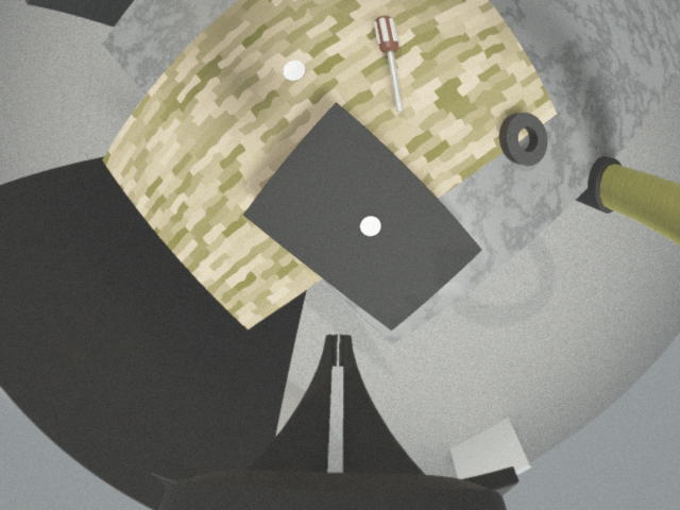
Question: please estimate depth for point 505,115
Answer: 27.2cm

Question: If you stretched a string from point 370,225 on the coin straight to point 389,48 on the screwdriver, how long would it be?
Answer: 19.3cm

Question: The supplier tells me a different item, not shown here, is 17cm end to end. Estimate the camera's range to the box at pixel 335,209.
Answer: 27cm

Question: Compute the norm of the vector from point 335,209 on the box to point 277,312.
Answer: 51.3cm

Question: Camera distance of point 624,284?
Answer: 132.3cm

